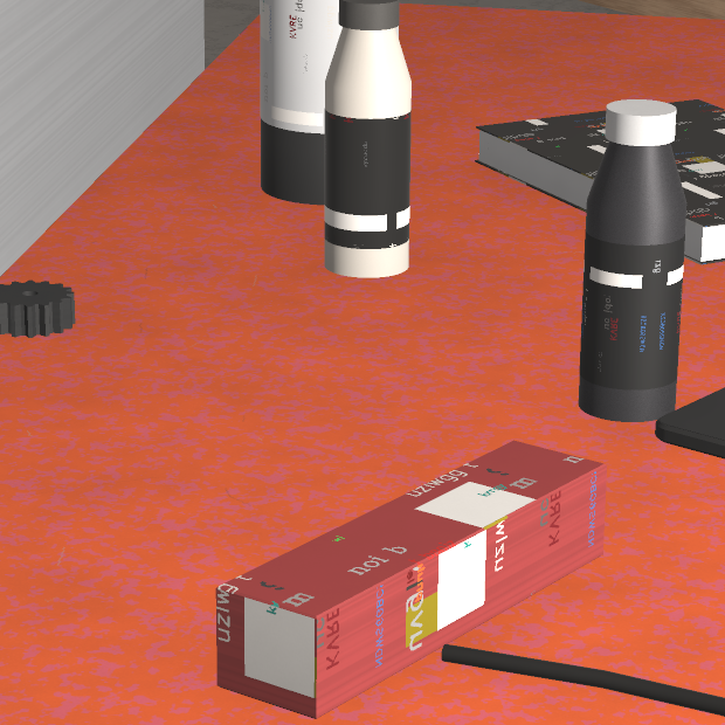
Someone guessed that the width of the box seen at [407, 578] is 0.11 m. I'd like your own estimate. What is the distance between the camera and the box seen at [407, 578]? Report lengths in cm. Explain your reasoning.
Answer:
Actual size: about 5.8 cm
Opposite edges: (378, 508), (446, 644)
Size in the image = sqrt((446 - 378)^2 + (644 - 508)^2) = 152 px
Focal length: about 2850 px
Distance from the camera = focal length * actual size / size in the image = 2850 * 5.8 / 152 = 108.8 cm
